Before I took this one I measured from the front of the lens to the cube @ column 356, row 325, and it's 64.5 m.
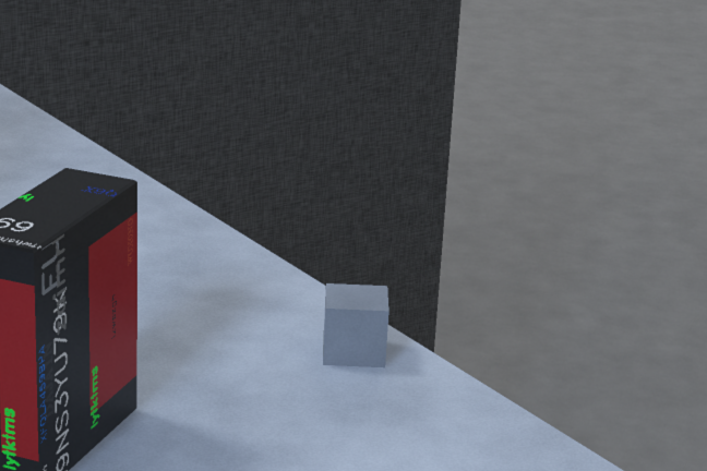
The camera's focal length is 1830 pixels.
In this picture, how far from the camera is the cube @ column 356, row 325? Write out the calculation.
64.5 m can't be right, so I'll go by the picture.
True size ≈ 2.3 cm
Edges: (324, 324), (388, 327)
Size in pixels = √((388 - 324)² + (327 - 324)²) = 64 px
Distance = focal length × true size / size in pixels = 1830 × 2.3 / 64 = 65.8 cm
